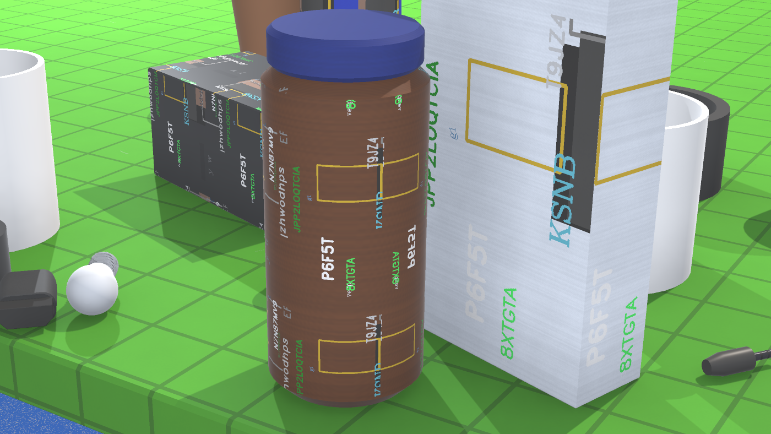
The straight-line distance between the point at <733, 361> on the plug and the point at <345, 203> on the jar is 7 inches.
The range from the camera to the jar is 17 inches.
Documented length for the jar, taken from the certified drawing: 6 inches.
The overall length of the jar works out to 6 inches.
